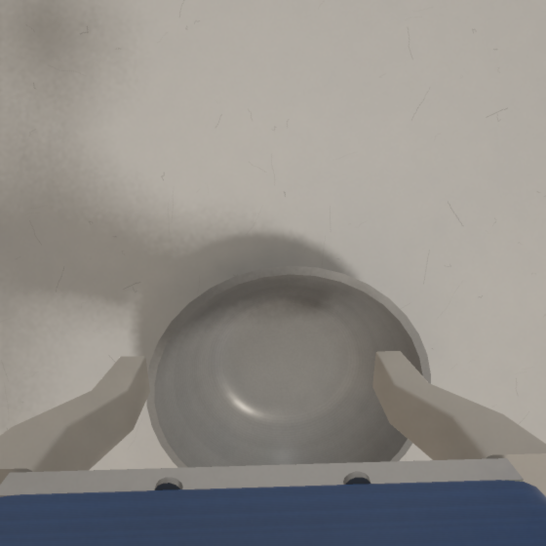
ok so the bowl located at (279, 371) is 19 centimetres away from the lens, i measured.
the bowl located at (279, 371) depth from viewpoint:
19 centimetres
